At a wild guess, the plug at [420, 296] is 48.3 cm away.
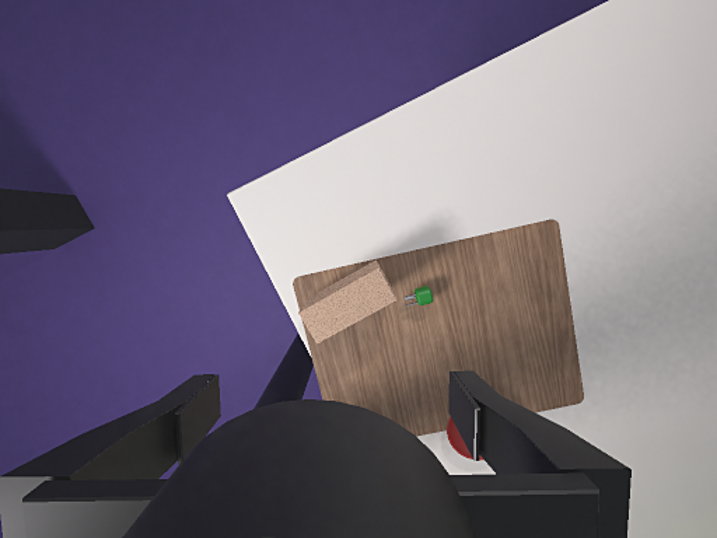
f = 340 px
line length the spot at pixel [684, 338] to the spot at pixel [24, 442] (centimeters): 236.7
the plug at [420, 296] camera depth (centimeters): 49.7
